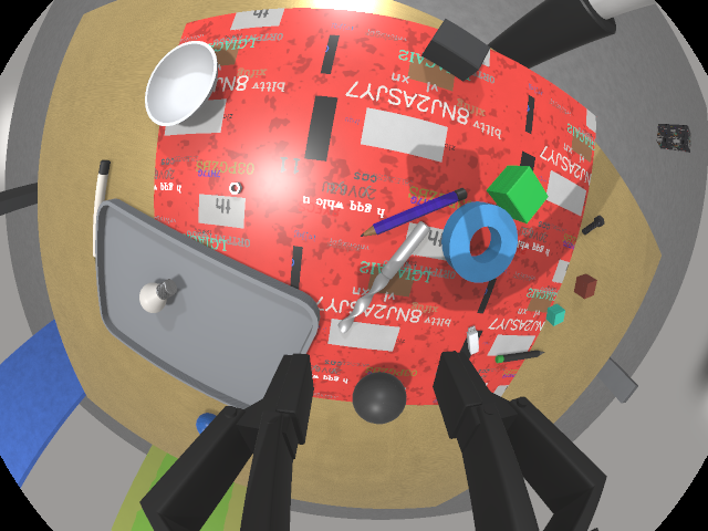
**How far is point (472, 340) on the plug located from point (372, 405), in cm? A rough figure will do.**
around 12 cm

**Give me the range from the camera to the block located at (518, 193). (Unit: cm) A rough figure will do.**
around 16 cm

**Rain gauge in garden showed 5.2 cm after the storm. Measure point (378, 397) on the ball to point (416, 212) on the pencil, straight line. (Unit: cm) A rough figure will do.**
around 17 cm

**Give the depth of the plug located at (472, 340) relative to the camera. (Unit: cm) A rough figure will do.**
around 24 cm

